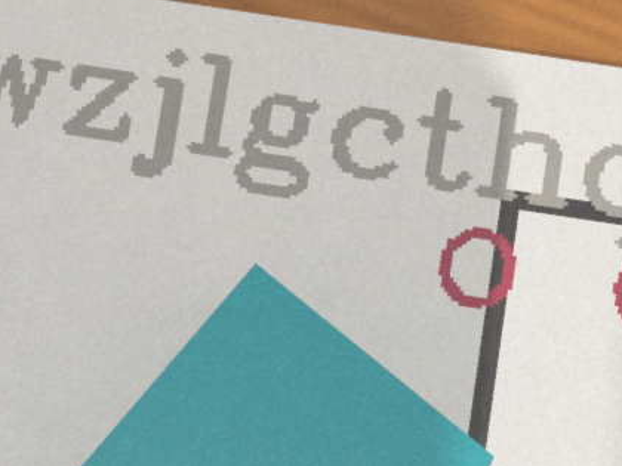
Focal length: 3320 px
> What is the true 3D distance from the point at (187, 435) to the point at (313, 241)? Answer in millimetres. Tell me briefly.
Around 42 millimetres.
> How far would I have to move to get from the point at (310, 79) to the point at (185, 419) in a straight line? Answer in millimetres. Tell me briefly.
Somewhere around 54 millimetres.
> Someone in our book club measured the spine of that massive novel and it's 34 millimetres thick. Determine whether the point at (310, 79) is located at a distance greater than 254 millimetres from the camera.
Yes.
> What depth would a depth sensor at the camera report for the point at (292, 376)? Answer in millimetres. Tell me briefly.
Roughly 321 millimetres.
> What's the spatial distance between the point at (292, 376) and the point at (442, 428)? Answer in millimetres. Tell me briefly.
Around 15 millimetres, point to point.
